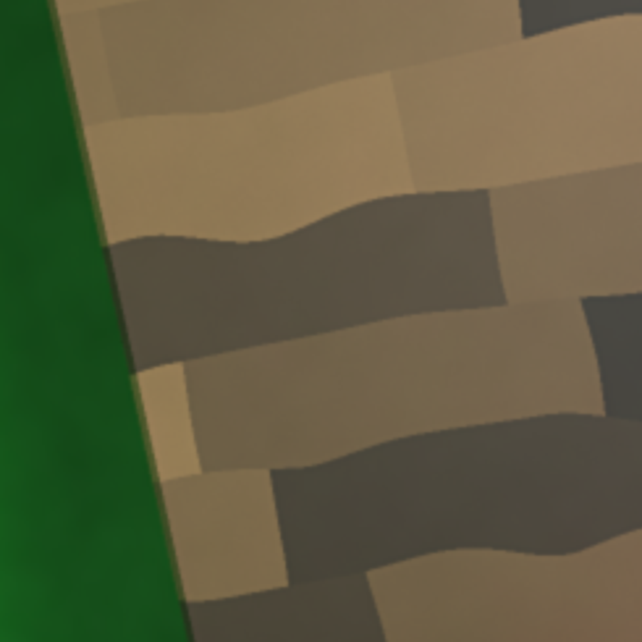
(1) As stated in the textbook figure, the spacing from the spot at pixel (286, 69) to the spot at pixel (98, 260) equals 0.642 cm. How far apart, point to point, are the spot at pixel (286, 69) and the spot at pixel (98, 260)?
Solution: About 0.642 meters, going by the photo. Is 0.642 cm a typo?
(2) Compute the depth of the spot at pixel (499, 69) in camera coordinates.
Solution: 0.206 meters
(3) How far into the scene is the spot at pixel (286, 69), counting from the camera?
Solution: 0.211 meters
